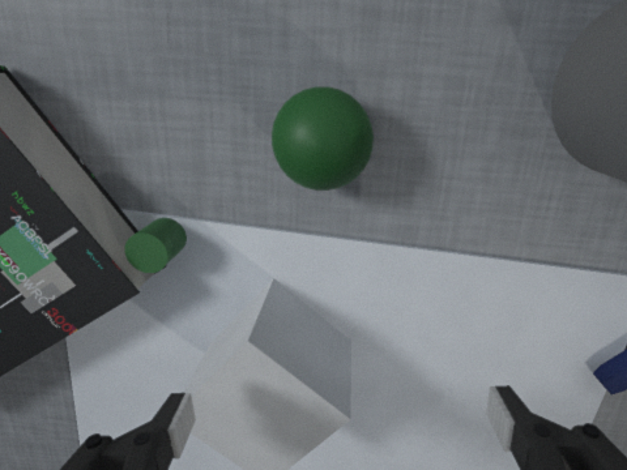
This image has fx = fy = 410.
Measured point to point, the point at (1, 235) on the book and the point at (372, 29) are 18.9 cm apart.
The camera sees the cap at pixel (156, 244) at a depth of 19.3 cm.
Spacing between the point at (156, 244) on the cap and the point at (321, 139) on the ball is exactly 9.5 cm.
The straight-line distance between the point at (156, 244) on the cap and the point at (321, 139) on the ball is 9.5 cm.
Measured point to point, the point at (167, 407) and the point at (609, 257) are 21.4 cm apart.
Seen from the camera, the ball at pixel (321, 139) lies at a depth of 15.3 cm.
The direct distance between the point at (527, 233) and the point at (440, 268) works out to 4.6 cm.
